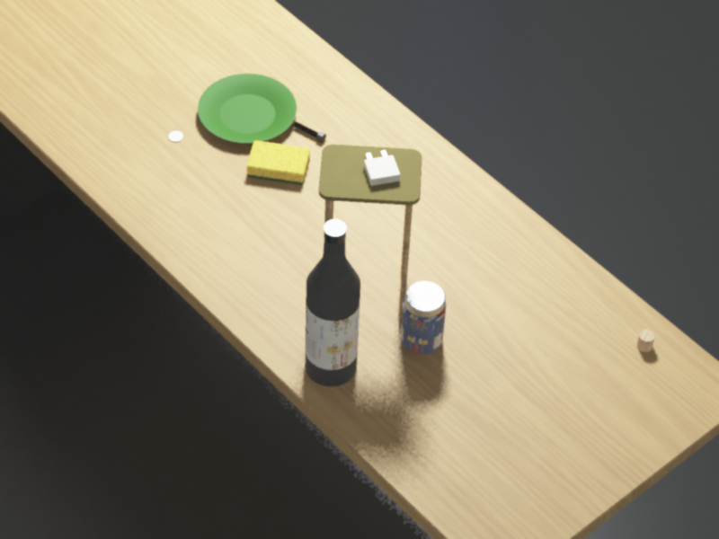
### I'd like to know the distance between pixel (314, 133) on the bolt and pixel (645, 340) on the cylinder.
I'd say 65 centimeters.

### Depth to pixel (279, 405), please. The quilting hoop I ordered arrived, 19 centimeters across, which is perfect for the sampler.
Depth: 350 centimeters.

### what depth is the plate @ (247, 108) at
312 centimeters from the camera.

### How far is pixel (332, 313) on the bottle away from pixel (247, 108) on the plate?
I get 60 centimeters.

